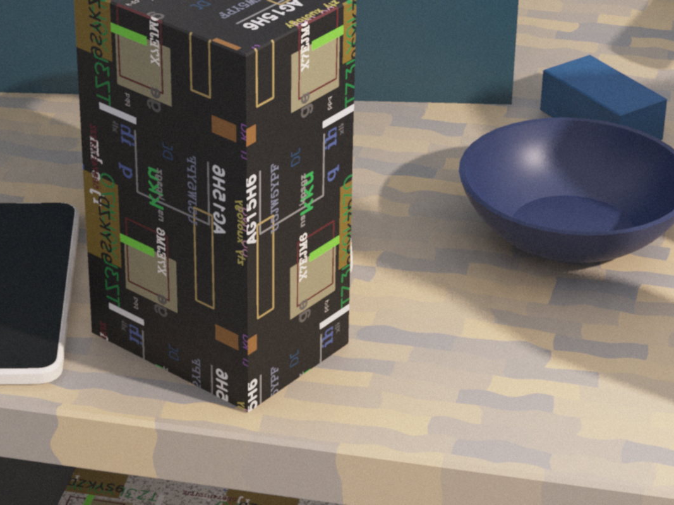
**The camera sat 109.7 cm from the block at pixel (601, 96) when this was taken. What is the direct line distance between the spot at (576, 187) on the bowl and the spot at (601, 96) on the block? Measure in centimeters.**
I get 6.7 cm.

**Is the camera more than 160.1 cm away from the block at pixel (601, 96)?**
no

